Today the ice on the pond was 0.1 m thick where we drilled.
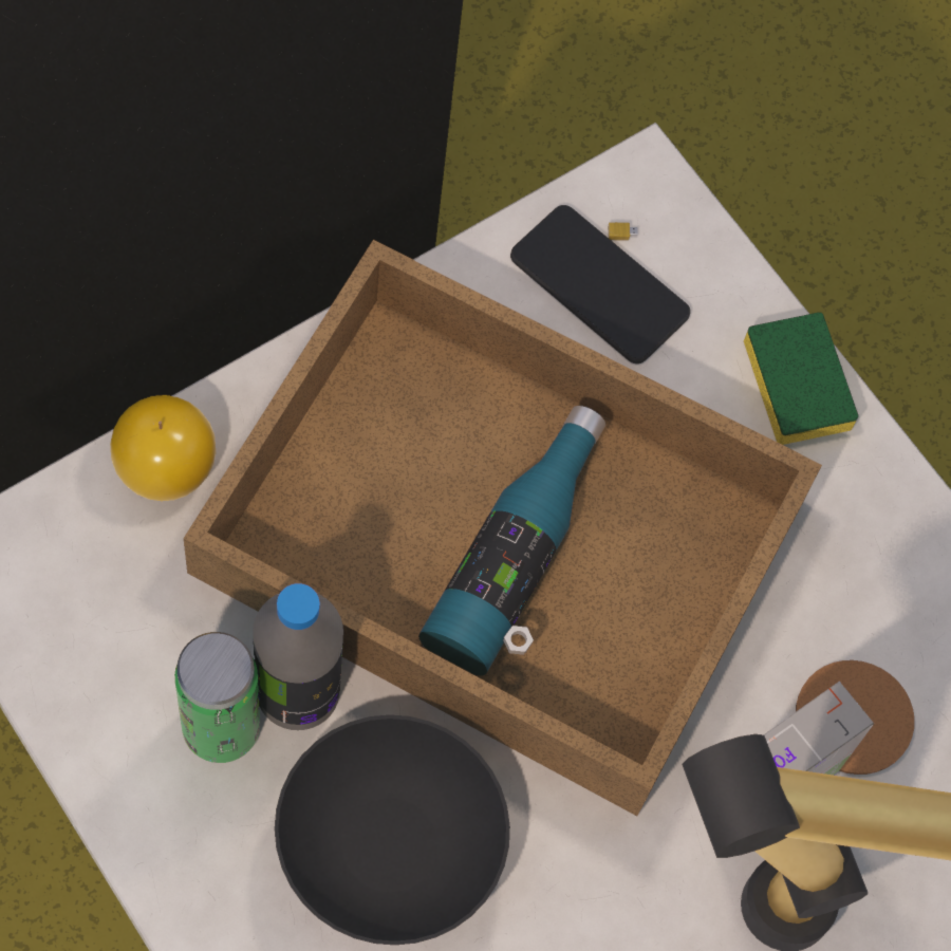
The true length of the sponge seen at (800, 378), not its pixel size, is 0.1 m.
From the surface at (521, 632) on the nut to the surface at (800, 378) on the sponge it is 0.3 m.
